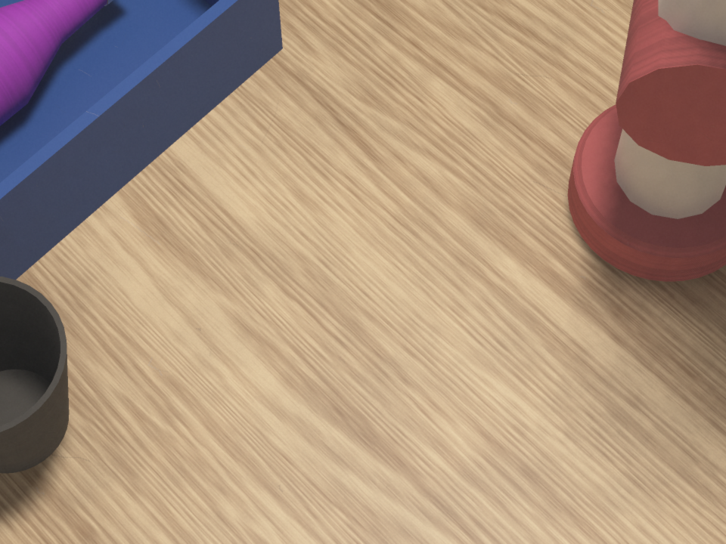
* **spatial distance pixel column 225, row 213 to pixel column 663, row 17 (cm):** 28.3
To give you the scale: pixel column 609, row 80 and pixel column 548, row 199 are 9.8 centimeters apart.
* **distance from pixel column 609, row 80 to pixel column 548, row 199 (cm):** 9.8
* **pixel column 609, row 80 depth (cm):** 97.1
